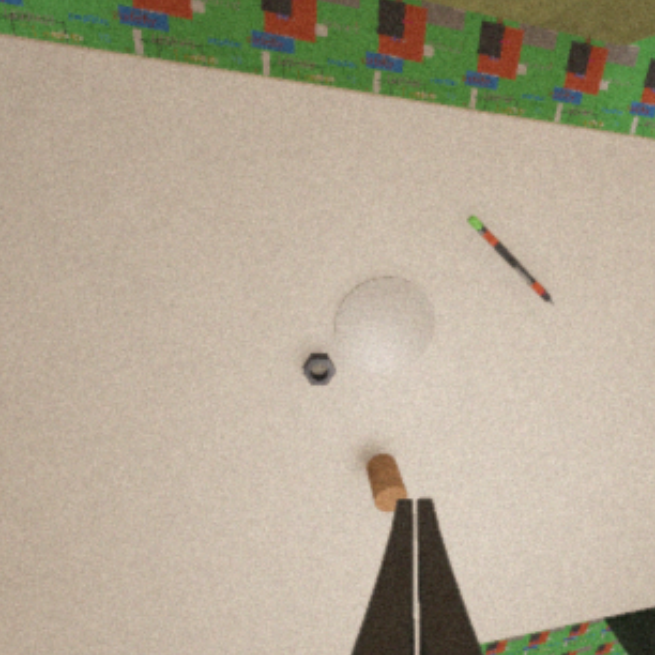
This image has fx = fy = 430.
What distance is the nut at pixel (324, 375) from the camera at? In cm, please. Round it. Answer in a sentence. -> The depth of the nut at pixel (324, 375) is 40 centimeters.
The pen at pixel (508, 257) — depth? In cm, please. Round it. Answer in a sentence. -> The camera depth at the pen at pixel (508, 257) is 37 centimeters.
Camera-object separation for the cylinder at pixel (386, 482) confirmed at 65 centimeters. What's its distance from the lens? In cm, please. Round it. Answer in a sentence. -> The z-distance from the camera to the cylinder at pixel (386, 482) is 65 centimeters.
